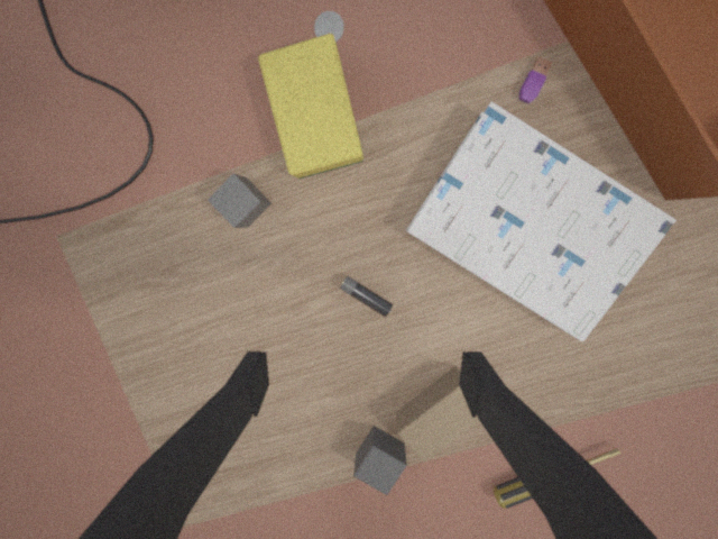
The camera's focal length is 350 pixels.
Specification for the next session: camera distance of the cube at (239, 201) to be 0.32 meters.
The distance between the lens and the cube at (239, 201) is 0.3 meters.
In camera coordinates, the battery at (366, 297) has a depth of 0.32 meters.
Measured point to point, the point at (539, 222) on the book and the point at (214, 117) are 0.29 meters apart.
